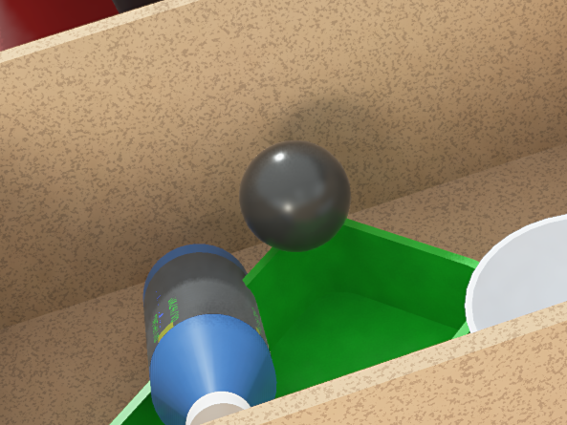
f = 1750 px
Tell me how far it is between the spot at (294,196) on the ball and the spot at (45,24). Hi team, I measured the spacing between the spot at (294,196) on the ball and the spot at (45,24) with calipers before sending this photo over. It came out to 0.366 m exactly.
0.366 m, going by the figure you gave.

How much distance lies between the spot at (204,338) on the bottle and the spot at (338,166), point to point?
It comes to 0.12 m.

